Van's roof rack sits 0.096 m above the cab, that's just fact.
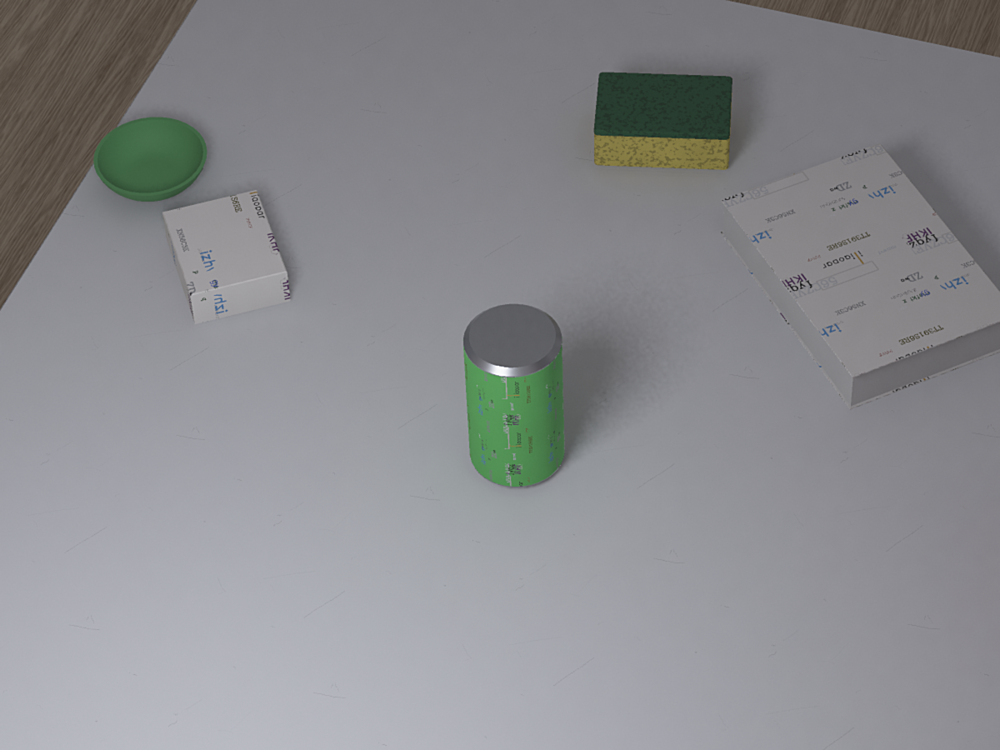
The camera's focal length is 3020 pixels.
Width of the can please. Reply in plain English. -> The width of the can is 0.06 m.
